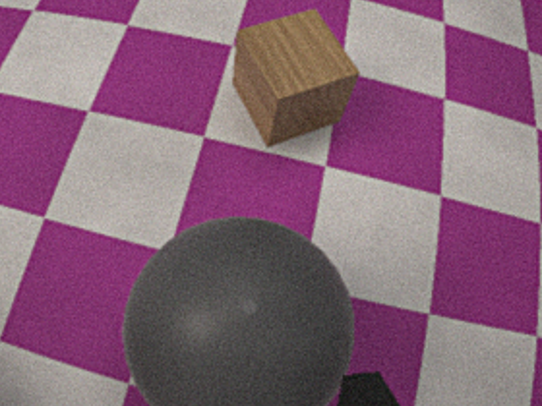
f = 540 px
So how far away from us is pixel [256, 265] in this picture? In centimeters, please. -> 12.8 cm.
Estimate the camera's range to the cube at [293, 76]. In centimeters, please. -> 19 cm.
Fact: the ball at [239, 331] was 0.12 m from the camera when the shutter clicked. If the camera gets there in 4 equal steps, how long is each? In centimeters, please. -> 3 cm.
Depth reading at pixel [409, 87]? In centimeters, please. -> 23.9 cm.
